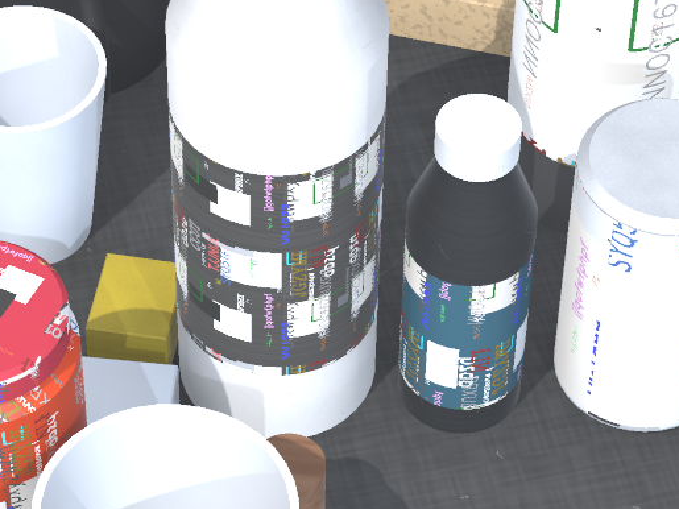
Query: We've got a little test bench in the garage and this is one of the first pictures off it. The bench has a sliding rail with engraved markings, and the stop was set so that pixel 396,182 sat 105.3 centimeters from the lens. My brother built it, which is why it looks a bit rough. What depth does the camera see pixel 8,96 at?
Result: The depth is 102 centimeters.
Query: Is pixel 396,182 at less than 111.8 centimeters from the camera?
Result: Yes
